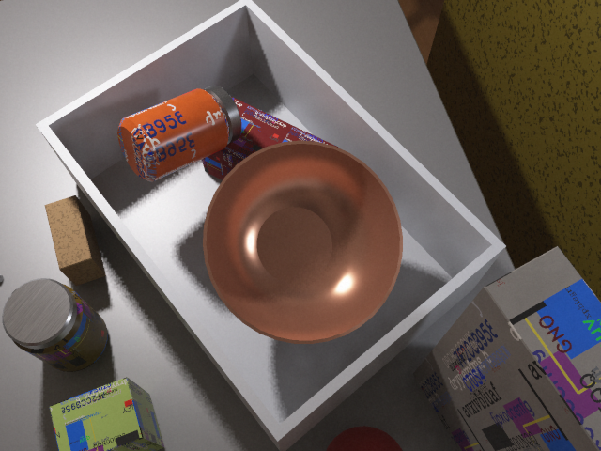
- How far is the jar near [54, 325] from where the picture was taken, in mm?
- 542 mm
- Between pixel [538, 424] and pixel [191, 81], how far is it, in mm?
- 505 mm
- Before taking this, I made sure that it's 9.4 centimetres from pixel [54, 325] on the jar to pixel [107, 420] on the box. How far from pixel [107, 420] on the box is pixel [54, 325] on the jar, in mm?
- 94 mm
